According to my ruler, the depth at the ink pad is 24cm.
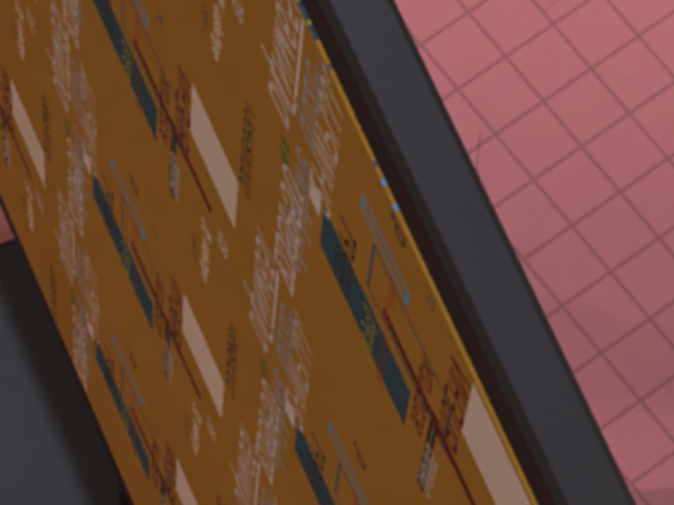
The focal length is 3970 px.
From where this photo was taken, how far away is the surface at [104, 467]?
~91cm.

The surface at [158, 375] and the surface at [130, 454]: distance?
~7cm.

